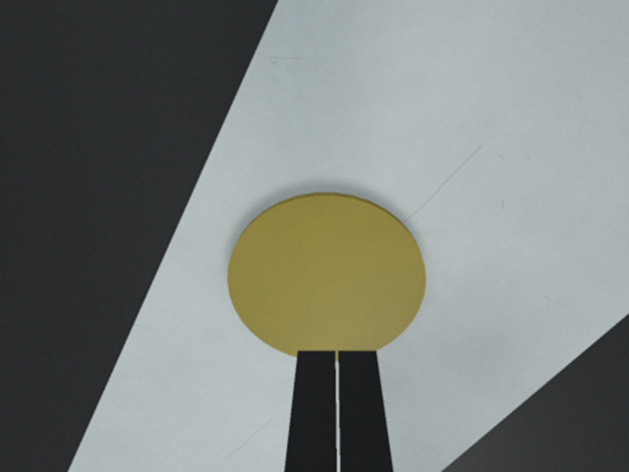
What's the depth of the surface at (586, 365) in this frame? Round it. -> 21 cm
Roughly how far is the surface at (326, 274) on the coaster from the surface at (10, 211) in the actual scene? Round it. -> 15 cm
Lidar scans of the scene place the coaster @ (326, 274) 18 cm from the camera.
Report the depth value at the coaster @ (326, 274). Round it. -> 18 cm
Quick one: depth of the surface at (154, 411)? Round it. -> 23 cm
